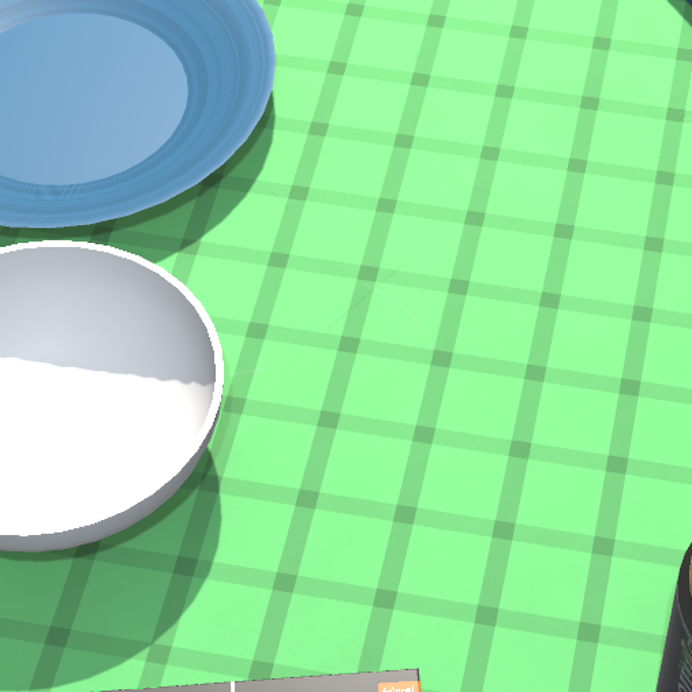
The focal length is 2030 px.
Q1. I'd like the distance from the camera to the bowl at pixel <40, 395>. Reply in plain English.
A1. That's 84.6 centimetres.

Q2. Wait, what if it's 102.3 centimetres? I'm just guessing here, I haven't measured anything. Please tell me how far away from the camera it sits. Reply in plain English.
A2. The bowl at pixel <40, 395> sits about 84.6 centimetres away.

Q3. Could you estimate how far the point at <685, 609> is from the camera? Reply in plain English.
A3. Roughly 66.7 centimetres.

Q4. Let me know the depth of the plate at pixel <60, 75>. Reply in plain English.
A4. Somewhere near 96 centimetres.

